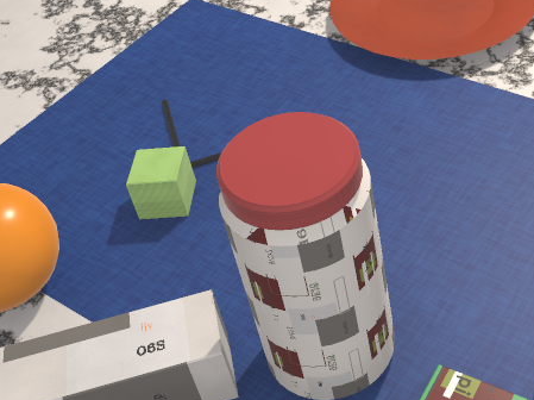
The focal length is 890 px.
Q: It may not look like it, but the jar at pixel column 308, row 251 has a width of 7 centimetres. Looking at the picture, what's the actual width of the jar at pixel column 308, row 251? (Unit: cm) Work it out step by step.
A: Real size ≈ 7.0 cm (as stated)
Answer: 7.0 cm
